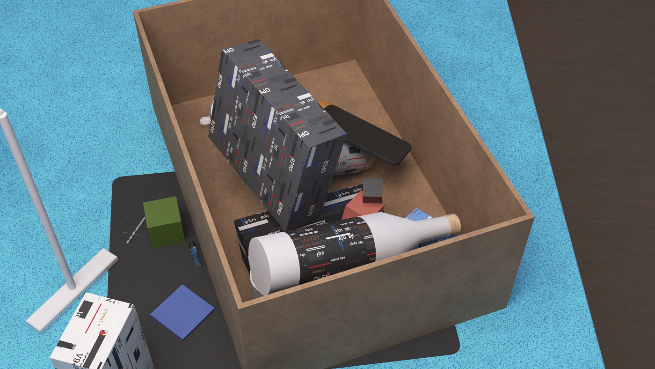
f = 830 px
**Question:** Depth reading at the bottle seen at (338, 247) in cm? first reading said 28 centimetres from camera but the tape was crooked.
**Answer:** About 107.7 centimetres

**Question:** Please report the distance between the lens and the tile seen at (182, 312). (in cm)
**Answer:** About 123.5 centimetres

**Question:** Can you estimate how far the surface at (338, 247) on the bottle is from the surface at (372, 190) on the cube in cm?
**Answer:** About 14.3 centimetres

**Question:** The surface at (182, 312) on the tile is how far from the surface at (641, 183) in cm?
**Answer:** About 171.5 centimetres

